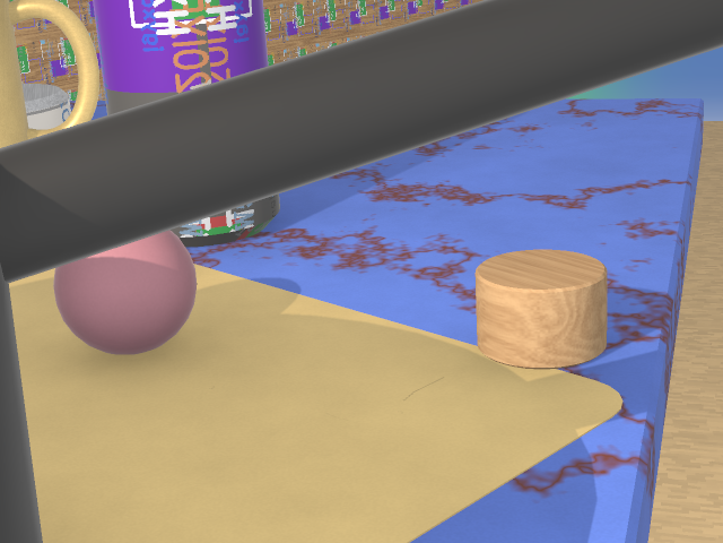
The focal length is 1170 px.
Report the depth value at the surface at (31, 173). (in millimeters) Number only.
190
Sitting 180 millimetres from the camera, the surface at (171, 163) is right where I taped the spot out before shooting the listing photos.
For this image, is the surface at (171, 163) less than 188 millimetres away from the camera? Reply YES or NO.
YES
